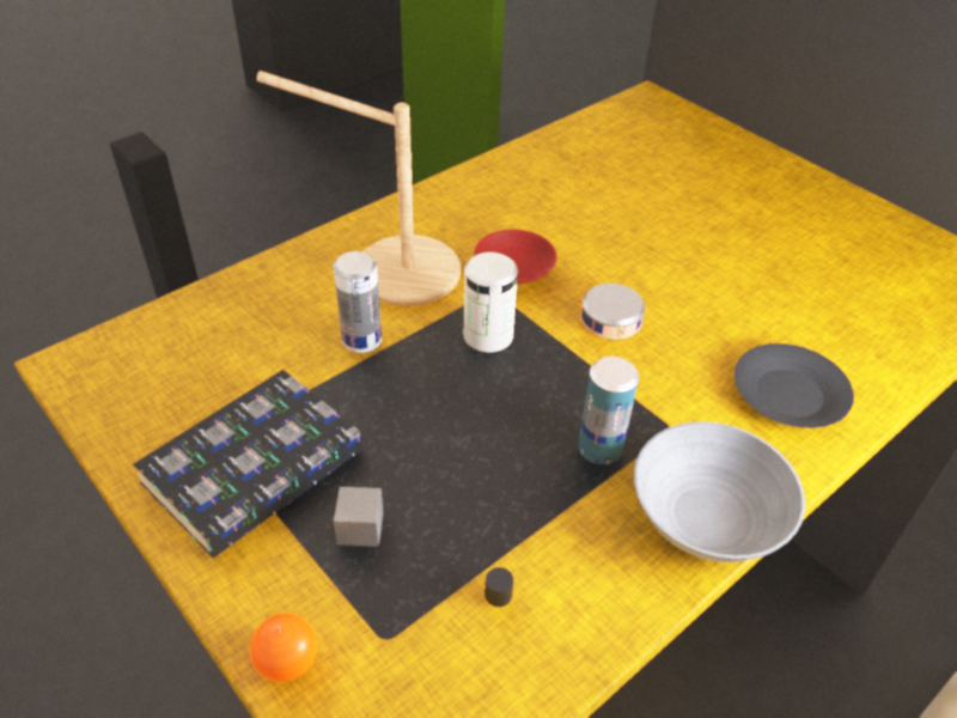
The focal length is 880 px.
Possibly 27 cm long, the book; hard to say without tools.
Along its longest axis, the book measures 21.2 cm.
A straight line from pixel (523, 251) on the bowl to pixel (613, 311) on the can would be 20.2 cm long.
